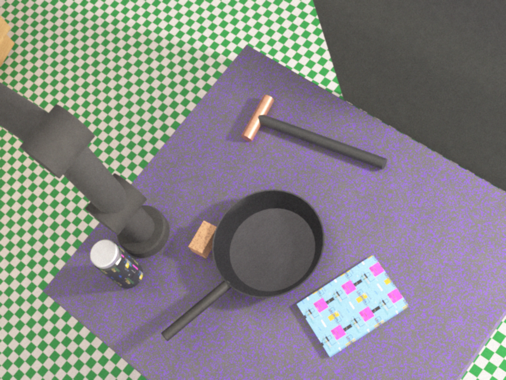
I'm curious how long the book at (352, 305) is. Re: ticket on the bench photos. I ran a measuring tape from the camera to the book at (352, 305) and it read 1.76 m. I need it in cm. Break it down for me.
Distance from the camera = 176.0 cm (your figure)
Edges: (313, 330), (391, 280)
Size in pixels = √((391 − 313)² + (330 − 280)²) = 93 px
Focal length ≈ 880 px
Real size = distance from the camera × size in pixels ÷ focal length = 176.0 × 93 ÷ 880 = 18.6 cm
